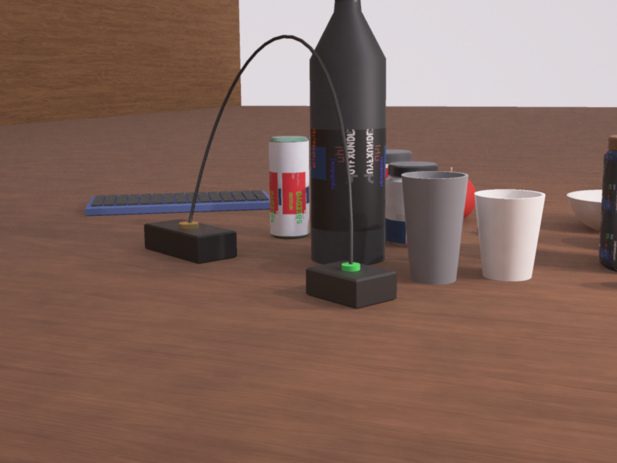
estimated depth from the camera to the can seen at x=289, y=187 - 114.3 cm
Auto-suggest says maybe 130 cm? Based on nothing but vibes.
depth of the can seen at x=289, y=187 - 114.3 cm
